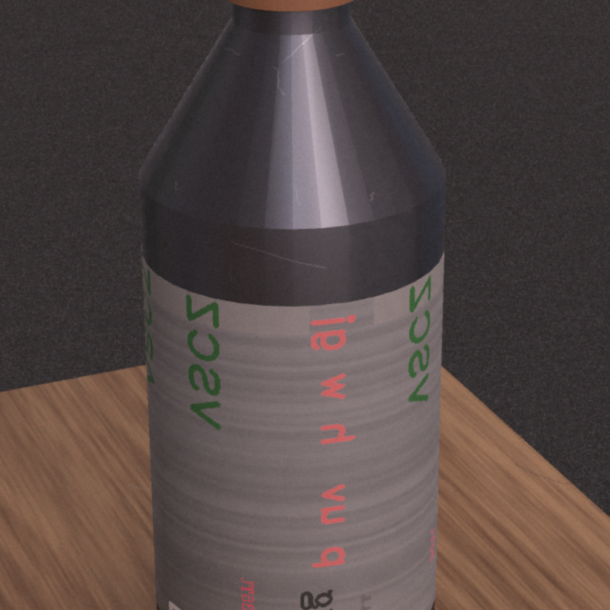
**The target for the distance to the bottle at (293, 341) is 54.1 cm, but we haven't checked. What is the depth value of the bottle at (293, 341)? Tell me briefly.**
Close to 43.7 cm.

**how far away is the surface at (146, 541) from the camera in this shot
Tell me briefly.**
It's about 55.1 cm away.

